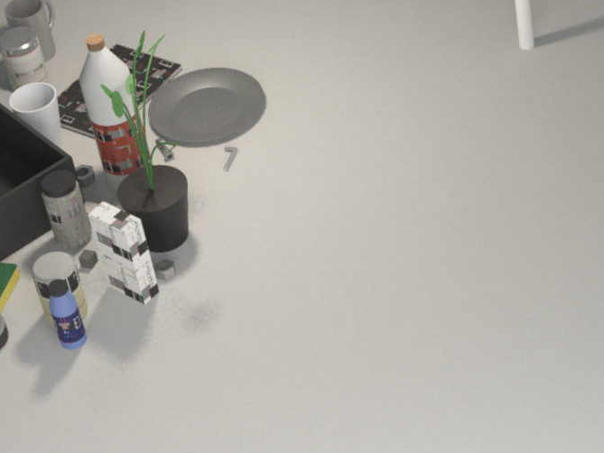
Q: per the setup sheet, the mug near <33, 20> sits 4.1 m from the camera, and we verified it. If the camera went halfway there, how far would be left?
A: 2.05 m
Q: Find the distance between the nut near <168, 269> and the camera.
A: 3.64 m
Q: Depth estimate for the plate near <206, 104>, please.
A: 3.99 m
